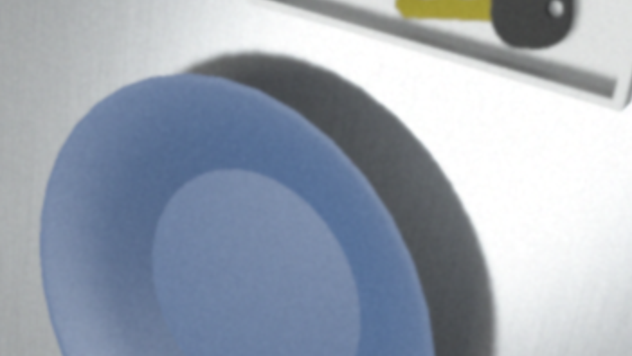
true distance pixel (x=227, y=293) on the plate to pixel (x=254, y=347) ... 0.019 m
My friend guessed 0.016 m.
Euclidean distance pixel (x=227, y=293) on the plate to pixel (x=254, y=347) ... 0.019 m
